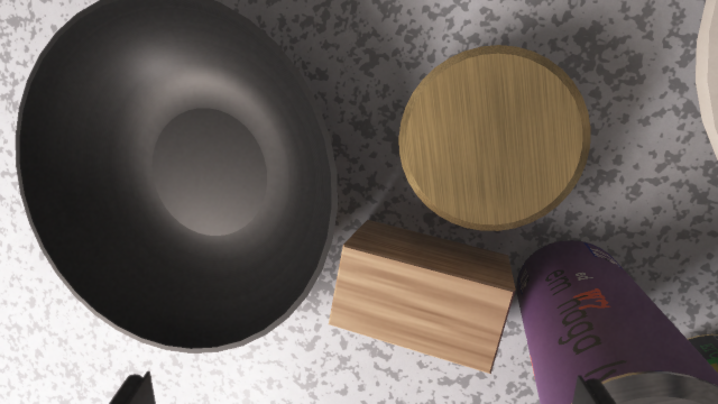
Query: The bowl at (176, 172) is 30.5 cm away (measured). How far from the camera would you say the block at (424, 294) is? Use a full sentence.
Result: In camera coordinates, the block at (424, 294) has a depth of 22.5 cm.
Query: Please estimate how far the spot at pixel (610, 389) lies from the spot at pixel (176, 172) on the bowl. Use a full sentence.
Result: The straight-line distance between the spot at pixel (176, 172) on the bowl and the spot at pixel (610, 389) is 27 cm.
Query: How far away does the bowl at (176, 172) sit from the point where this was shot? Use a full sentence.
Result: The distance from the camera to the bowl at (176, 172) is 30.5 cm.
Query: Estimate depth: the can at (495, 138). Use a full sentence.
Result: The can at (495, 138) has a depth from the camera of 22 cm.
